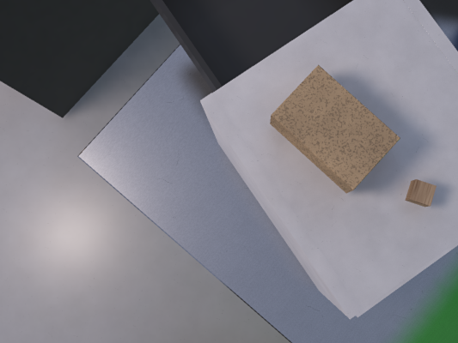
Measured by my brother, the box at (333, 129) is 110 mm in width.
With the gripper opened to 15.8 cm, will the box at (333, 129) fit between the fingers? Yes
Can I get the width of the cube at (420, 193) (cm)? Approximately 3.7 cm
